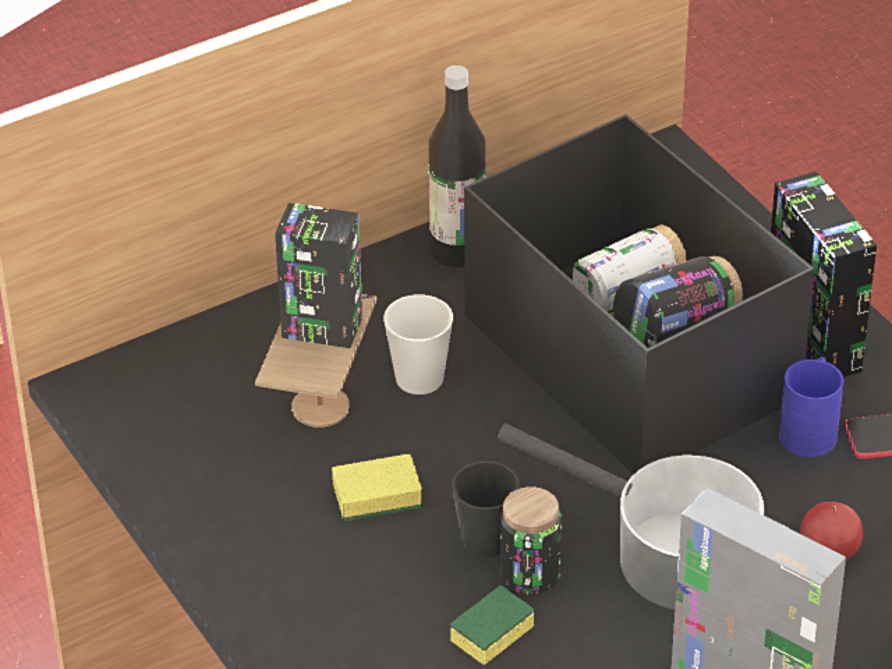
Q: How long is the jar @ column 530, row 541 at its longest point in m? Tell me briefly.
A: The true length of the jar @ column 530, row 541, not its pixel size, is 0.13 m.
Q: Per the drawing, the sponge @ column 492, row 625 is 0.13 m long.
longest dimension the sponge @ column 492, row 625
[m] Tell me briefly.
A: The overall length of the sponge @ column 492, row 625 works out to 0.13 m.
